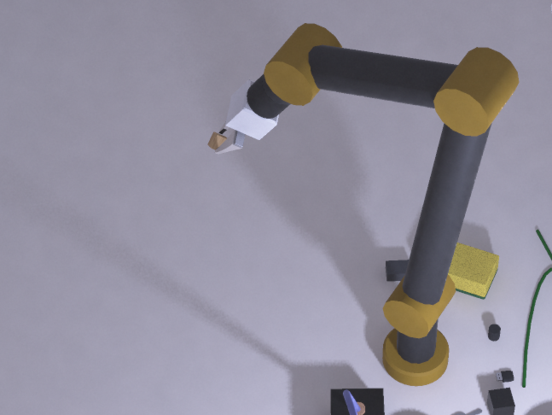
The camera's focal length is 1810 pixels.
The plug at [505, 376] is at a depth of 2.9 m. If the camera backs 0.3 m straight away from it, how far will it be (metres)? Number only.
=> 3.2
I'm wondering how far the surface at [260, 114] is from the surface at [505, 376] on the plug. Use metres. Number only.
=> 0.6
